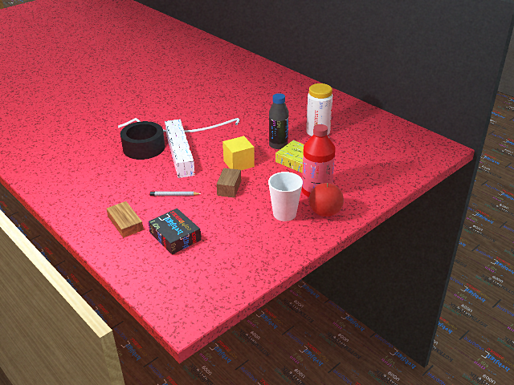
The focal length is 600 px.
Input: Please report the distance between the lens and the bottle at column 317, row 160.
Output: ~1.27 m.
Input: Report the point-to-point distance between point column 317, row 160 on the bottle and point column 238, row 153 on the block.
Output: ~0.21 m.
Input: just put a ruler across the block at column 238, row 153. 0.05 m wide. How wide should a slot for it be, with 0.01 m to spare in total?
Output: 0.06 m.
